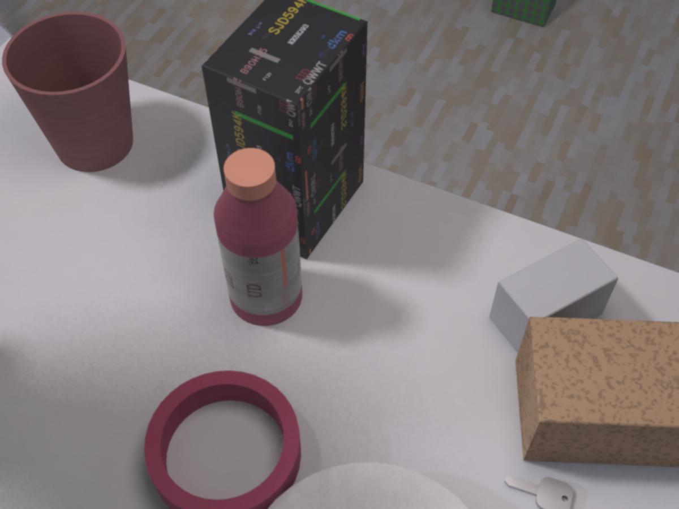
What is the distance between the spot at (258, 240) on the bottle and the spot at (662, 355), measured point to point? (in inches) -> around 10 inches
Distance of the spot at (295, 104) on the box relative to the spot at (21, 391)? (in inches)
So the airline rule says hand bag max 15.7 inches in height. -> around 10.6 inches
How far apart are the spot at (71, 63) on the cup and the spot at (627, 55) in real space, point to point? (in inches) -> around 69.3 inches
